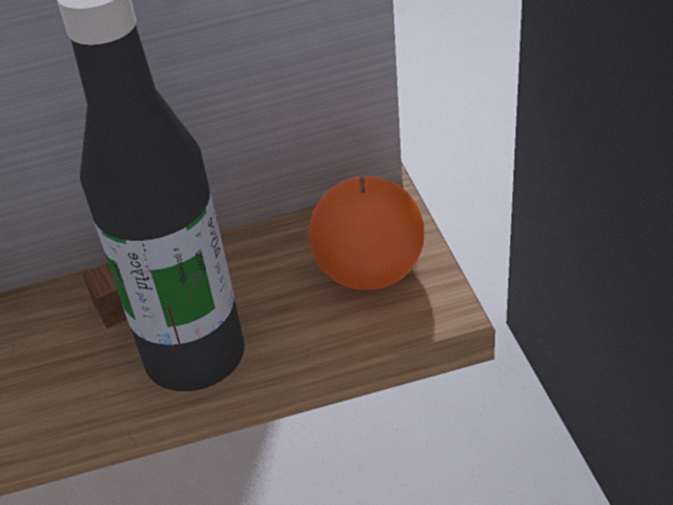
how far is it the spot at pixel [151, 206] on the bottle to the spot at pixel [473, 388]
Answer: Roughly 109 cm
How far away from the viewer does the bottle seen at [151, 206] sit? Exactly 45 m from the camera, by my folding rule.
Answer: It looks closer to 45 cm, so I'd double-check that 45 m.
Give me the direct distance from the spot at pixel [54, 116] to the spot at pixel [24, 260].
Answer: Roughly 10.6 cm
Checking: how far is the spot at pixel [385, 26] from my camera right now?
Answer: Roughly 57.9 cm
